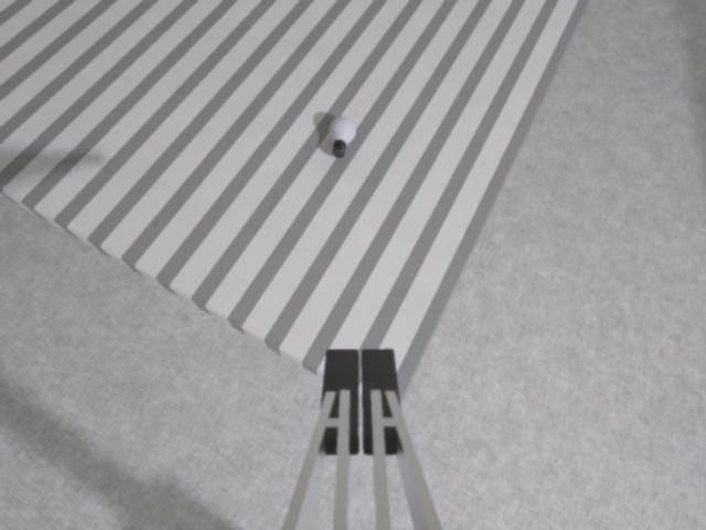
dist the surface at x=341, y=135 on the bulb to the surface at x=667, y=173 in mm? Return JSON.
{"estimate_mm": 1714}
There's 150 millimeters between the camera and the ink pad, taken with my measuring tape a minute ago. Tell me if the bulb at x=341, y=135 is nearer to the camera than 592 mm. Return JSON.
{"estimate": true}
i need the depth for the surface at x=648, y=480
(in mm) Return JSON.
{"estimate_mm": 1204}
